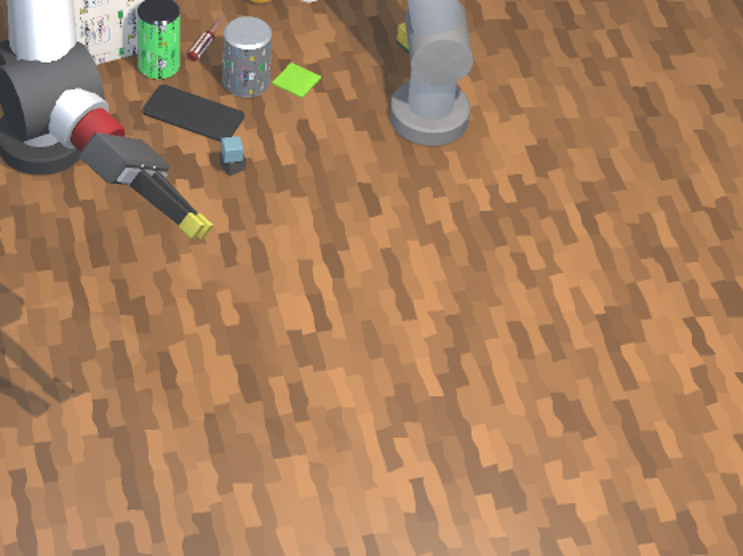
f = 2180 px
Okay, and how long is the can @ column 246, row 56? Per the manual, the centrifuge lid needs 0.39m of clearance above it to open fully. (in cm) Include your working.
Depth ≈ 337.6 cm
Endpoints: (245, 96), (248, 17)
Size in the image = √((248 − 245)² + (96 − 17)²) = 79 px
Real size = depth × size in the image / focal length = 337.6 × 79 / 2180 = 12.2 cm
